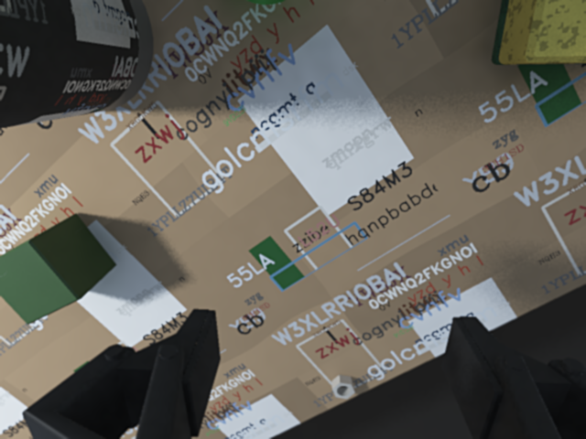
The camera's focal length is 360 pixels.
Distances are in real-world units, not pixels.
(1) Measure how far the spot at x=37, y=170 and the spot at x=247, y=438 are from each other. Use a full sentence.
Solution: A straight line from the spot at x=37, y=170 to the spot at x=247, y=438 would be 22.5 cm long.
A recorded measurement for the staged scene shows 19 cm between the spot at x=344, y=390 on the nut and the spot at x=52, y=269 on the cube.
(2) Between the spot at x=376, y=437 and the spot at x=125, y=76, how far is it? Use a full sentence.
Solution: Taking depth into account, the spot at x=125, y=76 and the spot at x=376, y=437 are 62.5 cm apart.
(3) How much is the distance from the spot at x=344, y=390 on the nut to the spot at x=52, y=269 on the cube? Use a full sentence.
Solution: In the real scene, the spot at x=344, y=390 on the nut and the spot at x=52, y=269 on the cube are separated by 19 cm, point to point.
